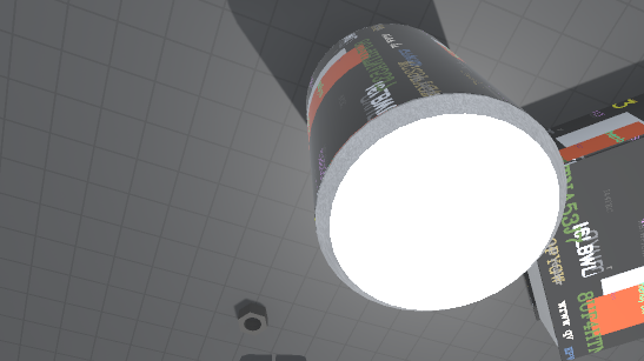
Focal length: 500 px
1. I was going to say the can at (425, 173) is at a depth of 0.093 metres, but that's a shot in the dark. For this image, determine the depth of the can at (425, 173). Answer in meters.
0.138 metres.
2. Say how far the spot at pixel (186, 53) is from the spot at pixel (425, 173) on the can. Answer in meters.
0.139 metres.
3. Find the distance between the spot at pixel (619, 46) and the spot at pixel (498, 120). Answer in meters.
0.148 metres.
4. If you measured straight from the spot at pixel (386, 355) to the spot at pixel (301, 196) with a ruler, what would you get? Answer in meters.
0.129 metres.
